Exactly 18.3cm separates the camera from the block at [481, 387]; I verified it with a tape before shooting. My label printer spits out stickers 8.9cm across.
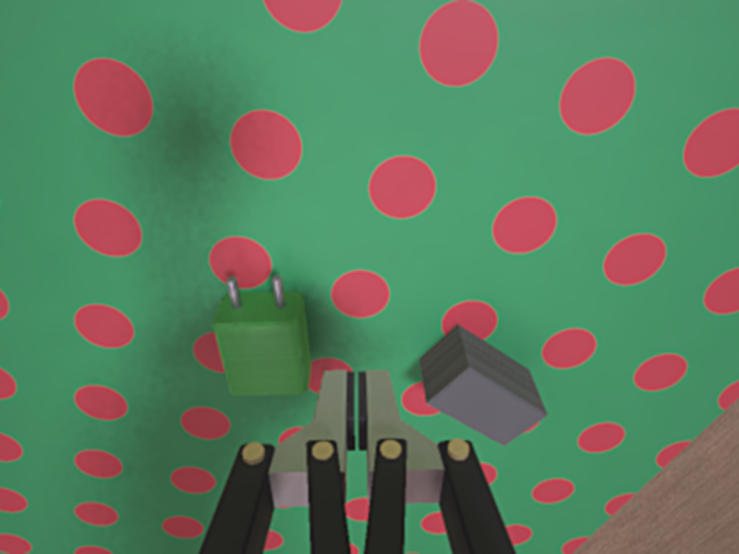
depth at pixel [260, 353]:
18.1cm
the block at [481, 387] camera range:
18.3cm
